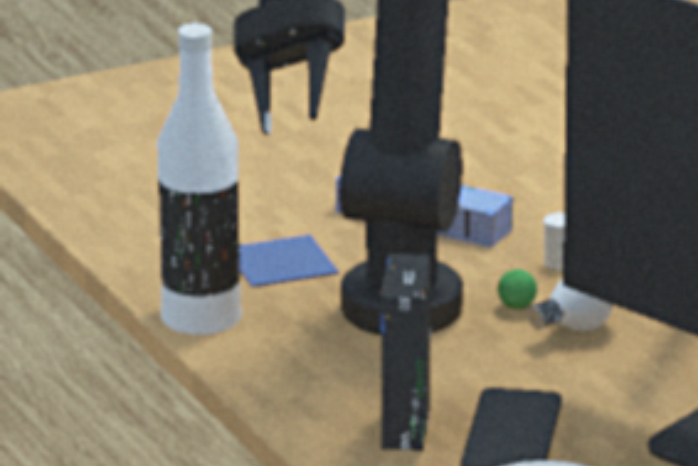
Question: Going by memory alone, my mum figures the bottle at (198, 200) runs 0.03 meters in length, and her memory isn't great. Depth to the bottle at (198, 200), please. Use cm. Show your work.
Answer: Real size ≈ 30.6 cm
Endpoints: (195, 25), (201, 331)
Size in pixels = √((201 − 195)² + (331 − 25)²) = 306 px
Focal length ≈ 4700 px
Distance = focal length × real size / size in pixels = 4700 × 30.6 / 306 = 470.0 cm
